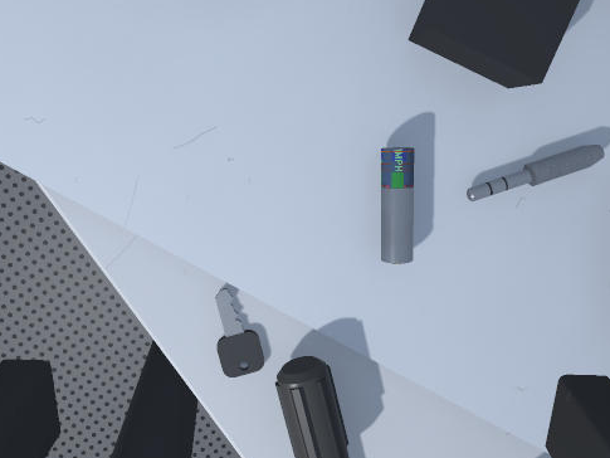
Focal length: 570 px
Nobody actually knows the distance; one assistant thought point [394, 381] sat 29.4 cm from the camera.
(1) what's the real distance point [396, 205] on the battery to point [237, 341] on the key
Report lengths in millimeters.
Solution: roughly 94mm
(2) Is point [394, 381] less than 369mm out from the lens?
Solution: yep
